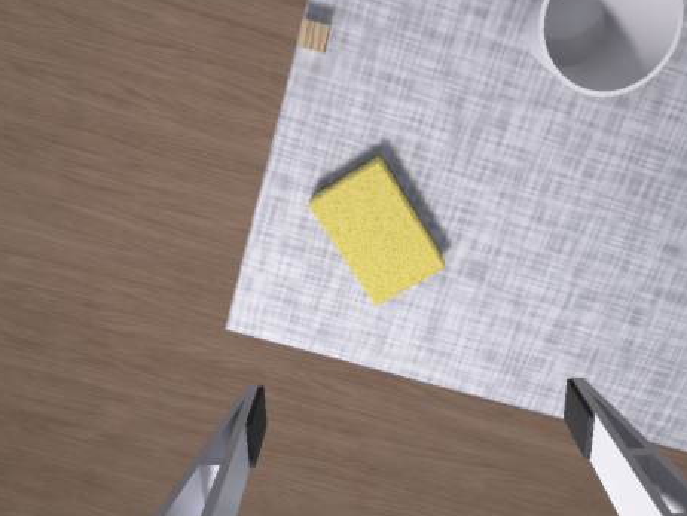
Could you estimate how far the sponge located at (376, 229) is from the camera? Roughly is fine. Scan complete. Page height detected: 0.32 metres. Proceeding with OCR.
Seen from the camera, the sponge located at (376, 229) lies at a depth of 0.43 metres.
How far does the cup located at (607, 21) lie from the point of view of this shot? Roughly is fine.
The scene depth at the cup located at (607, 21) is 0.39 metres.
